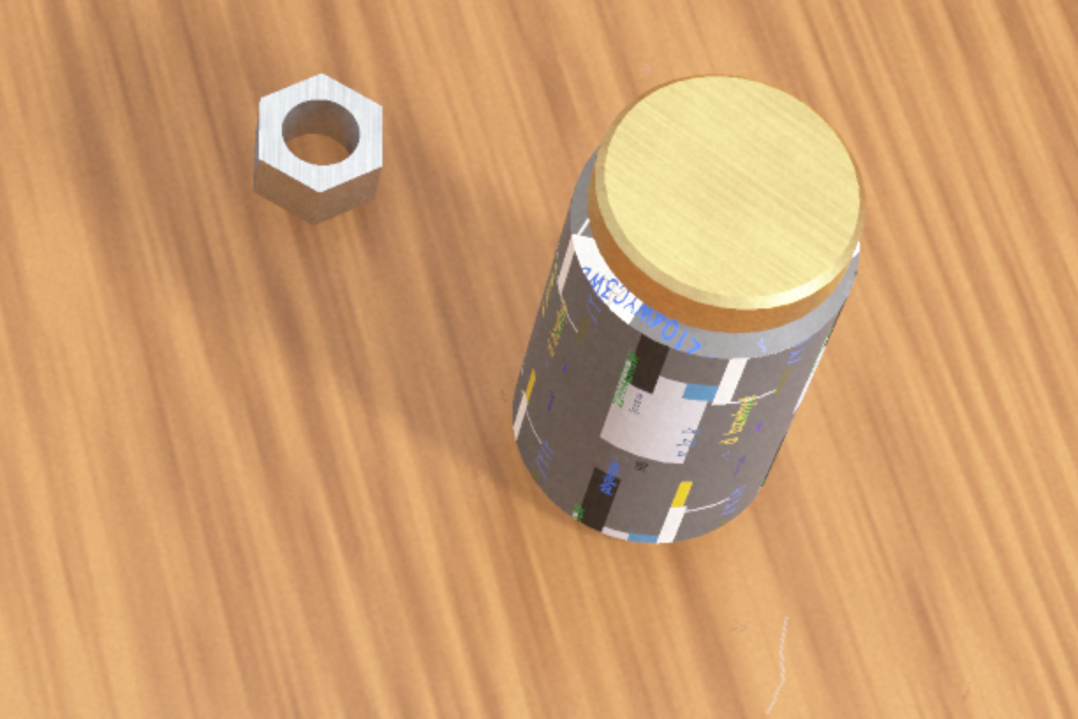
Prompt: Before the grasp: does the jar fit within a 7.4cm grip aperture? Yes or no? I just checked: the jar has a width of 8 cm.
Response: no

